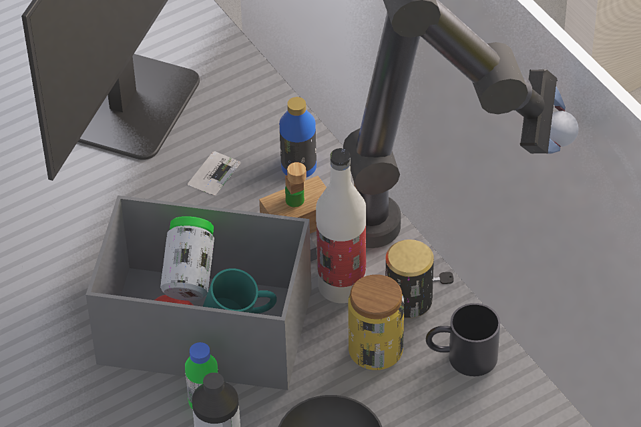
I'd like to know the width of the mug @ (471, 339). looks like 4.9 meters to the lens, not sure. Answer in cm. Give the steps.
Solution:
Depth: about 332.2 cm
Opposite edges: (451, 320), (497, 358)
Apparent size = sqrt((497 - 451)^2 + (358 - 320)^2) = 60 px
Focal length: about 2190 px
Physical size = depth * apparent size / focal length = 332.2 * 60 / 2190 = 9.1 cm
